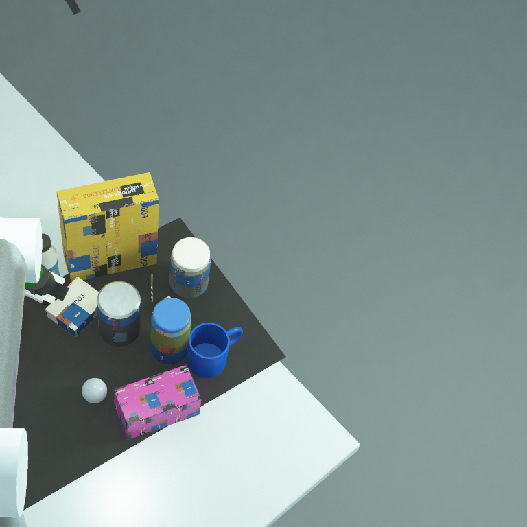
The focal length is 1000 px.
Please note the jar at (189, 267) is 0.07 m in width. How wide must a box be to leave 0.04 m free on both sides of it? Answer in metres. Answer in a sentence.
That comes to 0.15 m.
